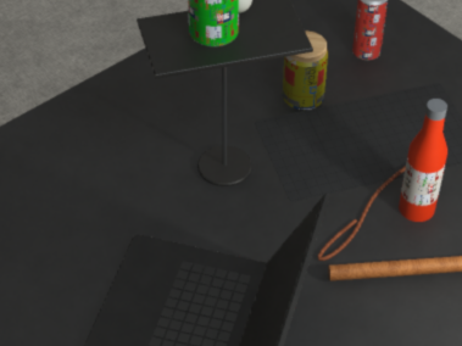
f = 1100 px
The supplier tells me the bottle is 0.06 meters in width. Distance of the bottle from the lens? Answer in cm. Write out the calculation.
Actual size ≈ 6.0 cm (as stated)
Edge pixels: (407, 156), (444, 163)
Apparent size = √((444 - 407)² + (163 - 156)²) = 38 px
Distance = focal length × actual size / apparent size = 1100 × 6.0 / 38 = 173.7 cm
